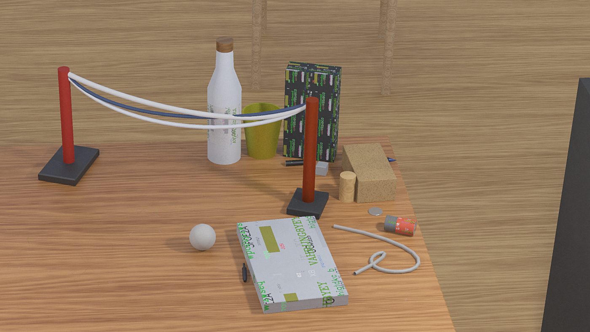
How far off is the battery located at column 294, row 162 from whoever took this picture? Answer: 2.48 meters.
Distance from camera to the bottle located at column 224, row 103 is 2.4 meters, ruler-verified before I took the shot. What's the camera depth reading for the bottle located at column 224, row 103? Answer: 2.4 meters.
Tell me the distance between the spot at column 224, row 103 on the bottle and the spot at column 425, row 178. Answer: 1.31 meters.
